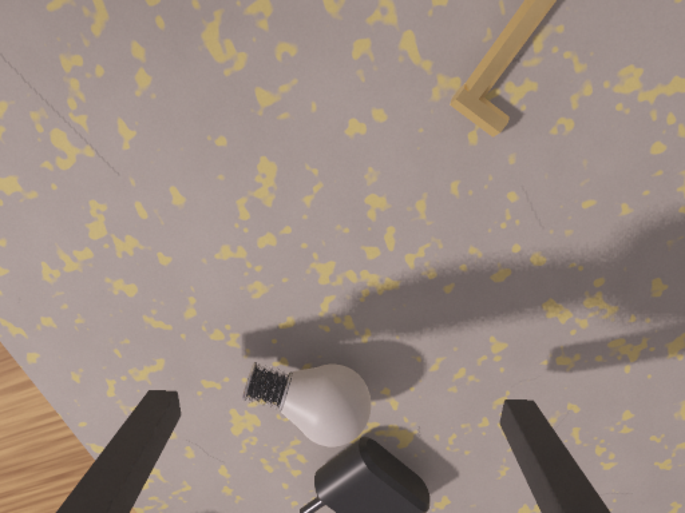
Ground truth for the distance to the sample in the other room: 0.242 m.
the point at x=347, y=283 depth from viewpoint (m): 0.138
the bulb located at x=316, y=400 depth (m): 0.129
